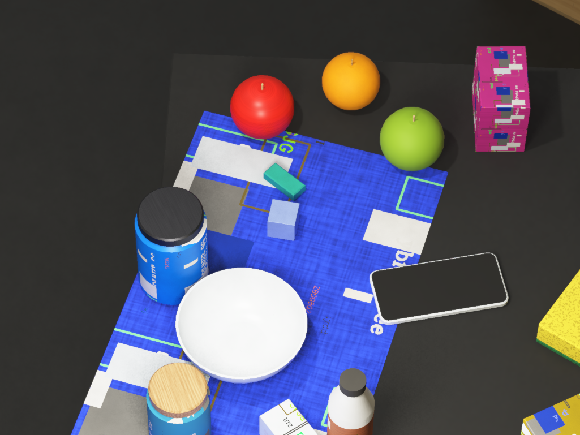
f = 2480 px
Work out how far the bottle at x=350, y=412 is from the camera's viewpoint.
2.76 metres
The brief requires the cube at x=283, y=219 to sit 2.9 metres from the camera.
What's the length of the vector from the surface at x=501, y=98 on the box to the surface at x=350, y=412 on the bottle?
0.51 metres
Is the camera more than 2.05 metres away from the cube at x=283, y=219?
Yes
